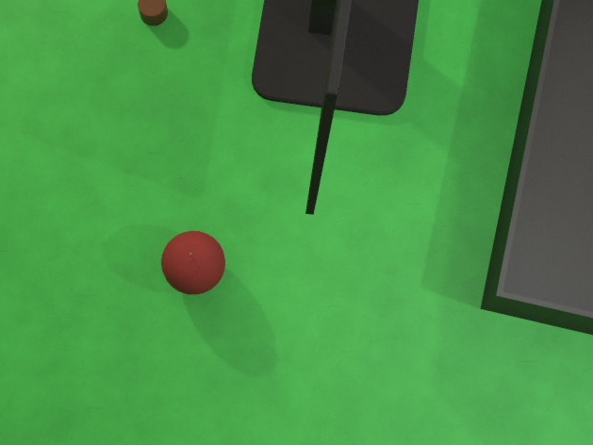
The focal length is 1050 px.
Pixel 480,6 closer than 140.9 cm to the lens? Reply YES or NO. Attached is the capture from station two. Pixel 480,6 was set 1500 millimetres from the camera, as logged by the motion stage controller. NO
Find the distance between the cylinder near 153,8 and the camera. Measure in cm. roughly 145.1 cm
